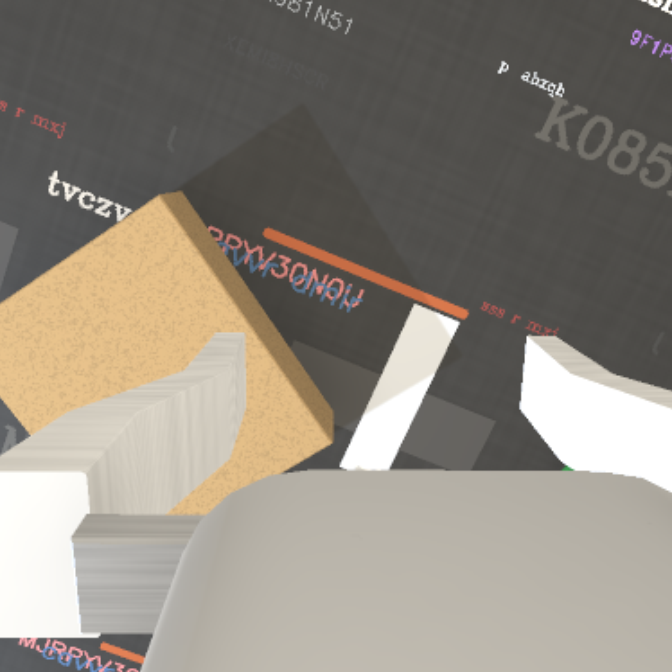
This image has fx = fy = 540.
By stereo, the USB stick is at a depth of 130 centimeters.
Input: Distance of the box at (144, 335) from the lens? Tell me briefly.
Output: Looks like 26.6 centimeters.
